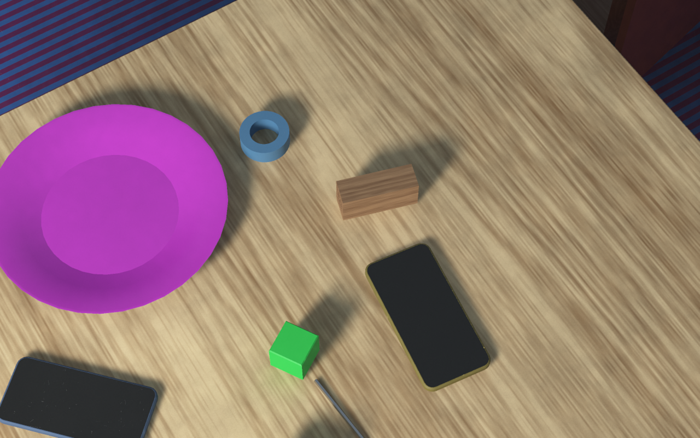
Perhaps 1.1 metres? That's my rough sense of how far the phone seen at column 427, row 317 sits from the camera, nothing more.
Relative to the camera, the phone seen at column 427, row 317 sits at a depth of 1.35 metres.
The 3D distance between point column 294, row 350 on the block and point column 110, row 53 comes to 1.14 metres.
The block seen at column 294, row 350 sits 1.3 metres from the camera.
